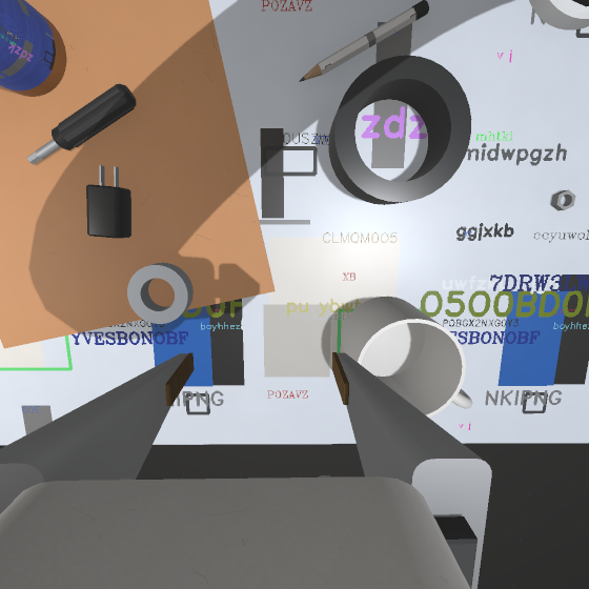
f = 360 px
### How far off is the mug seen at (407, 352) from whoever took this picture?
36.5 centimeters

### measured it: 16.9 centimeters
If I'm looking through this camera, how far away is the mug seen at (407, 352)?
16.9 centimeters

